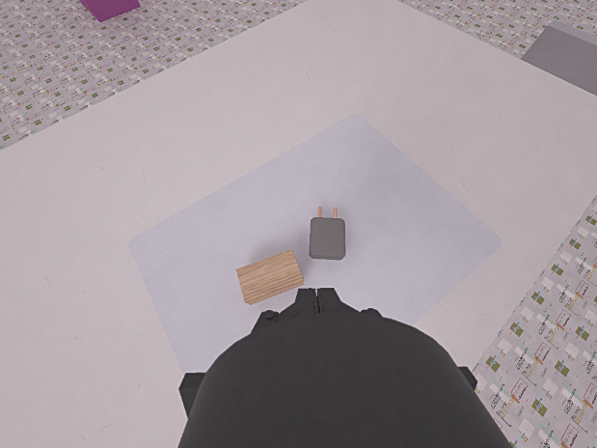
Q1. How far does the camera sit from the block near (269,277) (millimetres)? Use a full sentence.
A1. The camera sees the block near (269,277) at a depth of 231 mm.

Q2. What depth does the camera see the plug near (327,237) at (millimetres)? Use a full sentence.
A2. Seen from the camera, the plug near (327,237) lies at a depth of 256 mm.

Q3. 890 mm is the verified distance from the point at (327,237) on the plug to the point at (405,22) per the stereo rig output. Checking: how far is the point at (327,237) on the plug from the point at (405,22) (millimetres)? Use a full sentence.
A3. As the crow flies, the point at (327,237) on the plug to the point at (405,22) is 890 mm.

